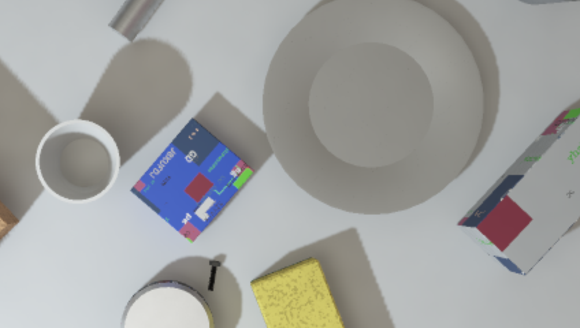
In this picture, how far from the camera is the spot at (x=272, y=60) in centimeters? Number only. 115.6
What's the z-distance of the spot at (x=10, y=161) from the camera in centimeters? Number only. 114.8
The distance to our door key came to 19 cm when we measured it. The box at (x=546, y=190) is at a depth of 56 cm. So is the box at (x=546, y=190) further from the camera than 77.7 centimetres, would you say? no
